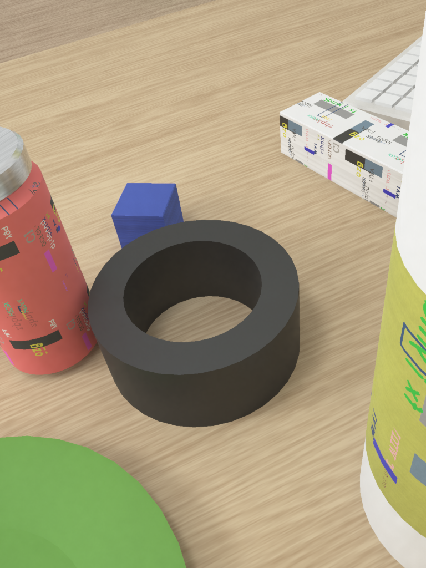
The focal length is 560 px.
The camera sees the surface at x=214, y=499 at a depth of 10.5 inches.
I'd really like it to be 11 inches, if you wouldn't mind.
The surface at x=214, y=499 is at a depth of 10.5 inches.
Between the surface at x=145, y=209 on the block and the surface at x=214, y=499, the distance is 7.6 inches.
